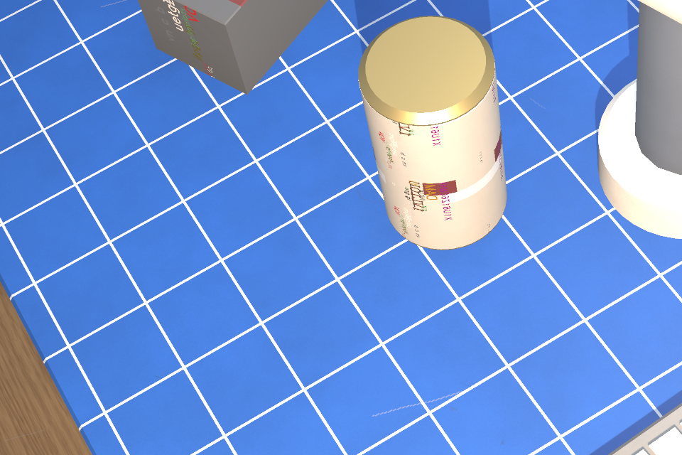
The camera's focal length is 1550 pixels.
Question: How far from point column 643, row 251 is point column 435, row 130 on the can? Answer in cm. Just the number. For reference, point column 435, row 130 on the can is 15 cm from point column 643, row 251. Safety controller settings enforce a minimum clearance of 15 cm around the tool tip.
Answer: 15

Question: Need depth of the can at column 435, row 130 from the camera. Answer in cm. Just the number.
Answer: 72.9

